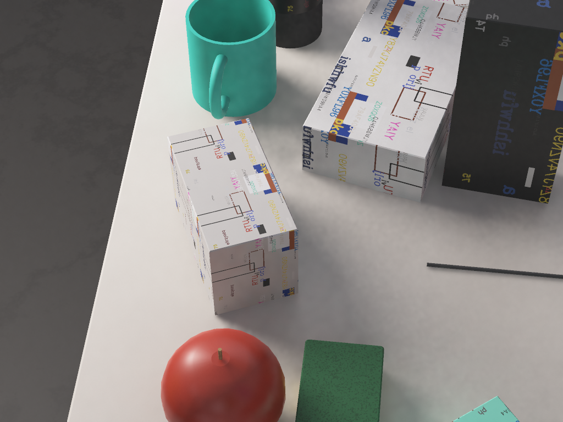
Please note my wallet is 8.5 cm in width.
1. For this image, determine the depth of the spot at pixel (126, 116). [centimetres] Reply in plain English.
Somewhere near 194.8 cm.
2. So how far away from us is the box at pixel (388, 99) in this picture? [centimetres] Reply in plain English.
About 92.5 cm from the camera.
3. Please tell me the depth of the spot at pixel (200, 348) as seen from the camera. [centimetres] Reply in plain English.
73.6 cm, roughly.
